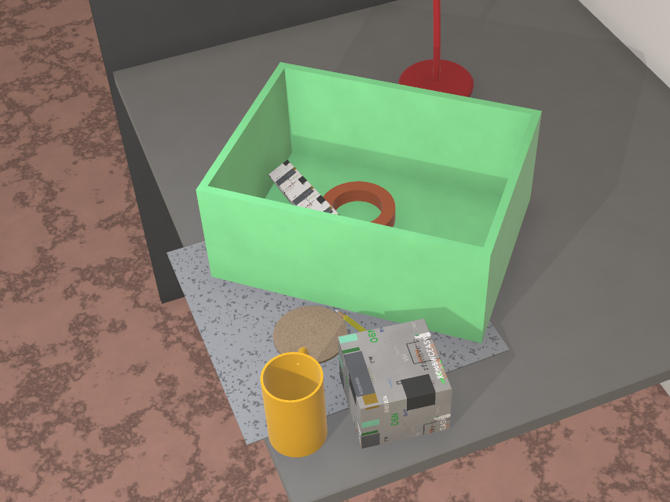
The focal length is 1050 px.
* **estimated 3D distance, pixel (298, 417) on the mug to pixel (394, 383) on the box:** 12 cm
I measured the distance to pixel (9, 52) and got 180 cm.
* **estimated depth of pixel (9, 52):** 180 cm
